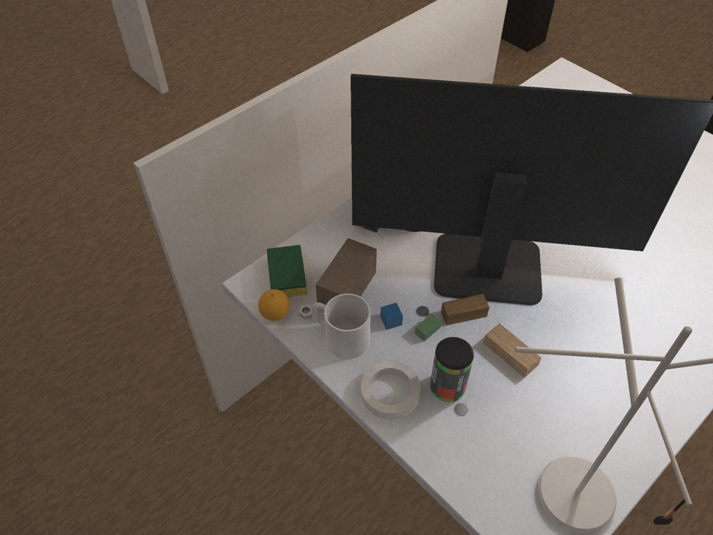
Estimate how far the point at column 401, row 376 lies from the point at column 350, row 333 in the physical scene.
Approx. 133 mm
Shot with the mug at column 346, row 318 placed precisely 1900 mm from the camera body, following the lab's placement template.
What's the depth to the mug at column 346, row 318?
1900 mm
